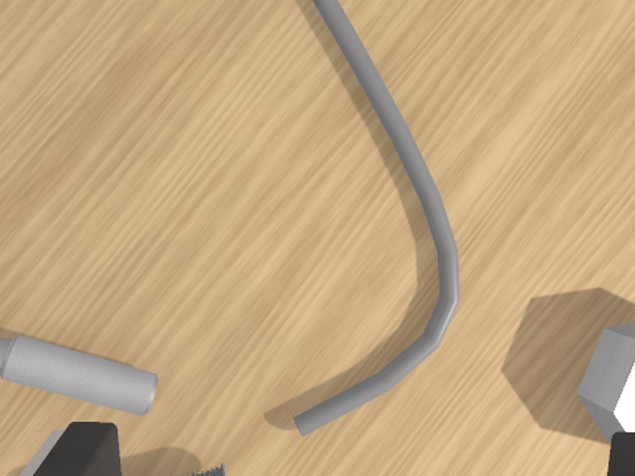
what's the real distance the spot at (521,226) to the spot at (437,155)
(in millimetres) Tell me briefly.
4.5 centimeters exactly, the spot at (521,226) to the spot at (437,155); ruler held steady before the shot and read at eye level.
You said it's 45 mm.
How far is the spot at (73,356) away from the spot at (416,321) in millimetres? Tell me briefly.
I get 122 mm.
